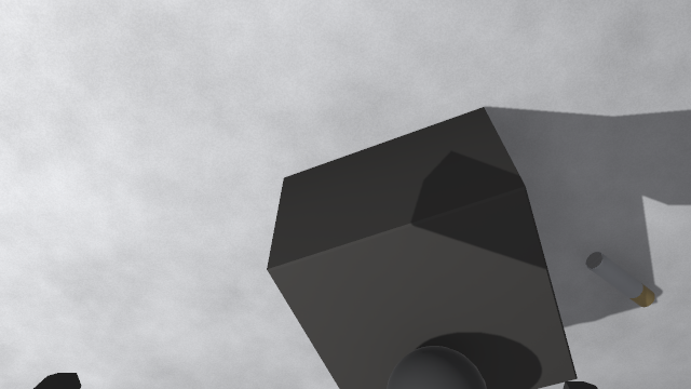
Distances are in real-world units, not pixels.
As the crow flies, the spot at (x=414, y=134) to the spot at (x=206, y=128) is 9.5 centimetres.
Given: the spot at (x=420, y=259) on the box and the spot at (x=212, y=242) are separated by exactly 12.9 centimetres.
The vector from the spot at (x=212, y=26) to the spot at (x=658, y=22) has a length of 18.6 centimetres.
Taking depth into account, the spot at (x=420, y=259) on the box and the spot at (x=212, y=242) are 12.9 centimetres apart.
